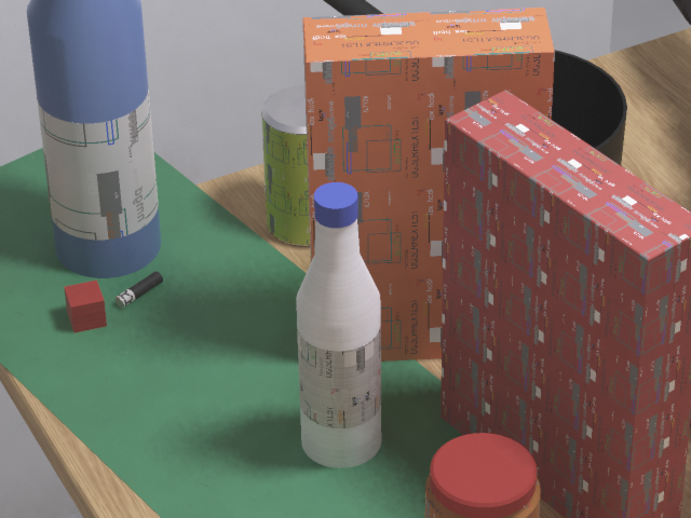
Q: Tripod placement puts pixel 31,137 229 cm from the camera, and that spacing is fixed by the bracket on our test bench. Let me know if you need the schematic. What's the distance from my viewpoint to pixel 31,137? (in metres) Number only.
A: 2.29
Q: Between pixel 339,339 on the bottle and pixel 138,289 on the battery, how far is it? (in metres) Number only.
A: 0.28
